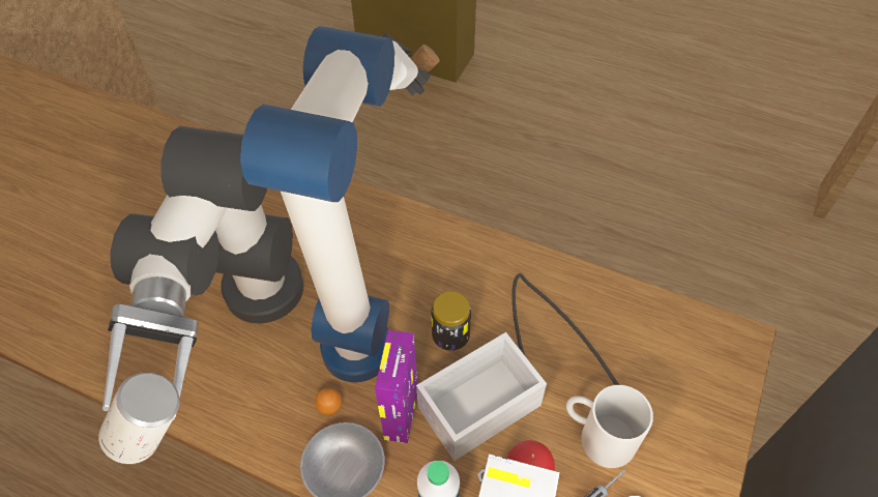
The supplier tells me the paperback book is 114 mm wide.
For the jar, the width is 62 mm.
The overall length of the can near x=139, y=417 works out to 123 mm.
